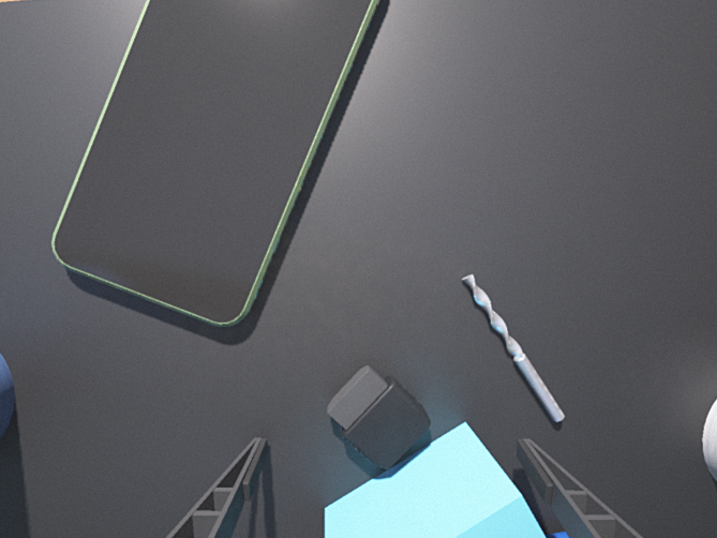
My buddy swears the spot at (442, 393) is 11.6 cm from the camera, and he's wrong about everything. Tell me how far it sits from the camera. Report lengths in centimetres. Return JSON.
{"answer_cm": 15.7}
